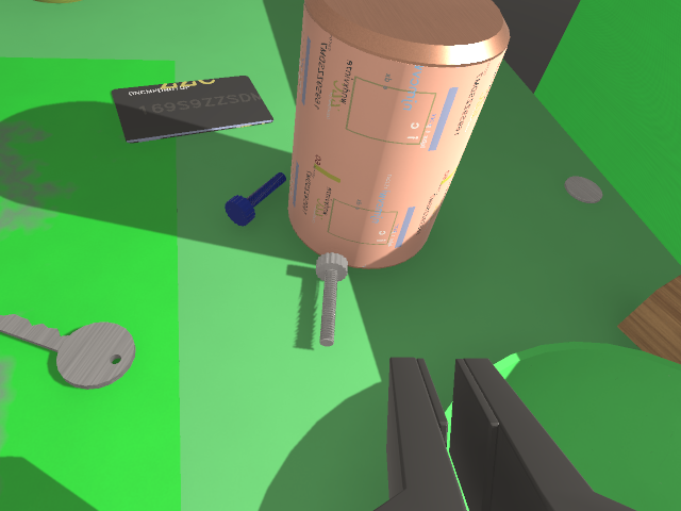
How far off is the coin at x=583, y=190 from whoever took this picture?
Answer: 29 cm.
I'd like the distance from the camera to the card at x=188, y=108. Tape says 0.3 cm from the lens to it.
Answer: About 28.9 cm, going by the photo. Is 0.3 cm a typo?
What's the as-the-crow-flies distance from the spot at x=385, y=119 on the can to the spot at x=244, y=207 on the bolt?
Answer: 9.1 cm.
